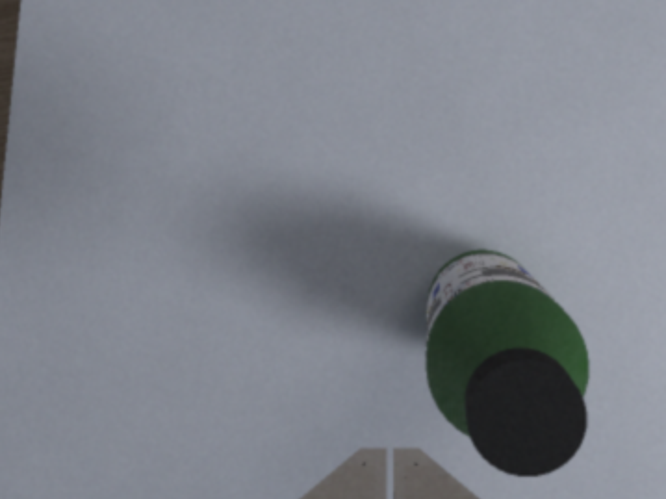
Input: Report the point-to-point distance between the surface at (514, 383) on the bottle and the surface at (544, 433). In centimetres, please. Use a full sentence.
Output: The 3D distance between the surface at (514, 383) on the bottle and the surface at (544, 433) comes to 1.5cm.
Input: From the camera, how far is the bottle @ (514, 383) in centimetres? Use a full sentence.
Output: The depth of the bottle @ (514, 383) is 18.8cm.
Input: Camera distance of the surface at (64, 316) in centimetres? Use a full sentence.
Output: The depth of the surface at (64, 316) is 37.2cm.
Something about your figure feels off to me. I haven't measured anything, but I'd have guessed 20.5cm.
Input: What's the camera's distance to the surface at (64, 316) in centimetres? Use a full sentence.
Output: Seen from the camera, the surface at (64, 316) lies at a depth of 37.2cm.
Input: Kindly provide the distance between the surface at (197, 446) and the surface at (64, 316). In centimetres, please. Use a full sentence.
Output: The Euclidean distance from the surface at (197, 446) to the surface at (64, 316) measures 9cm.
